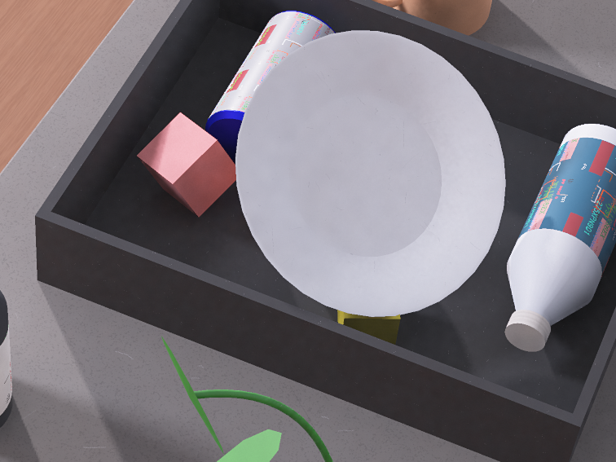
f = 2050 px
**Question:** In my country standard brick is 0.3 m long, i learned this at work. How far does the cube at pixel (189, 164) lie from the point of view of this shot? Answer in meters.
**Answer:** about 1.5 m

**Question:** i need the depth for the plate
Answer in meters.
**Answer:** about 1.5 m

